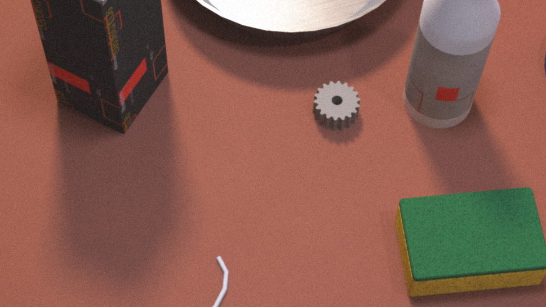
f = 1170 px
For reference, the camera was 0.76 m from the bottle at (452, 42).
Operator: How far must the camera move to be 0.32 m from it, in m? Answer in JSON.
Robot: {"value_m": 0.44}
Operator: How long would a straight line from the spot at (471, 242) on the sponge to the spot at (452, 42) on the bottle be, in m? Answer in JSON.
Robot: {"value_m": 0.133}
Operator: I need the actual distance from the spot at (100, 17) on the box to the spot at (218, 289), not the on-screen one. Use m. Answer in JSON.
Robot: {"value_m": 0.202}
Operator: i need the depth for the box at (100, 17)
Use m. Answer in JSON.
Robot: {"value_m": 0.721}
